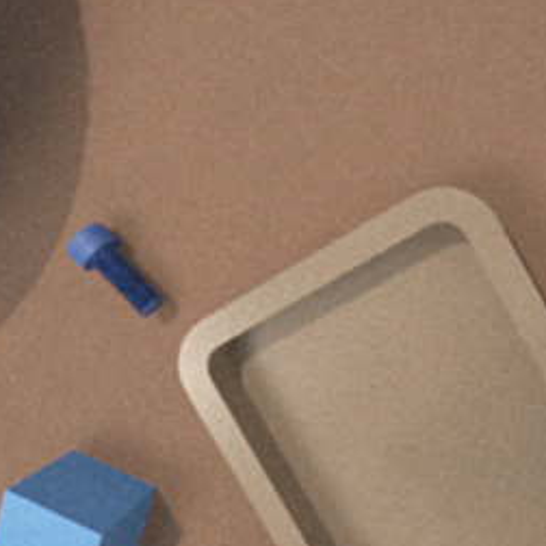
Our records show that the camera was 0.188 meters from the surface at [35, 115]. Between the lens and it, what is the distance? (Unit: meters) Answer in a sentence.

The surface at [35, 115] has a depth from the camera of 0.188 meters.

